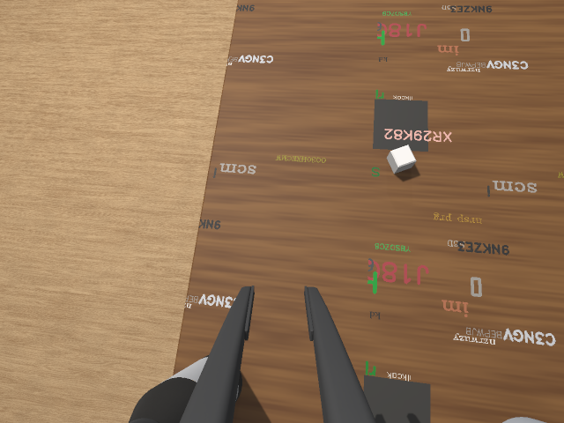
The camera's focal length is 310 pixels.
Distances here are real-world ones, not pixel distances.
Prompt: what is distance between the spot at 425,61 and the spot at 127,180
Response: That's roughly 1.216 m.

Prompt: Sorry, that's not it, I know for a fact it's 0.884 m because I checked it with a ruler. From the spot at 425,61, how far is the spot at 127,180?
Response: 0.884 m, going by the figure you gave.

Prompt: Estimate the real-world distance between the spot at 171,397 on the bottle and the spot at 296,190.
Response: 0.146 m

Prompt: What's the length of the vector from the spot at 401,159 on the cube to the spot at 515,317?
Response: 0.121 m

